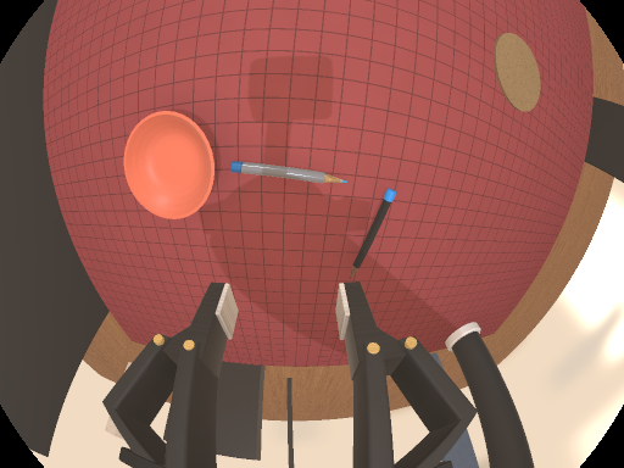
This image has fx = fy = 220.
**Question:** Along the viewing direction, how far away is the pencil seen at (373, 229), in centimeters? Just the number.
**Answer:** 22

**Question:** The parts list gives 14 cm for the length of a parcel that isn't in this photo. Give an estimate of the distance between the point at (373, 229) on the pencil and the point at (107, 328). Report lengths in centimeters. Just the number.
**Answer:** 271

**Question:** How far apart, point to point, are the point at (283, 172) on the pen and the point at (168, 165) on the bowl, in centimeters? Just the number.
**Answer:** 11

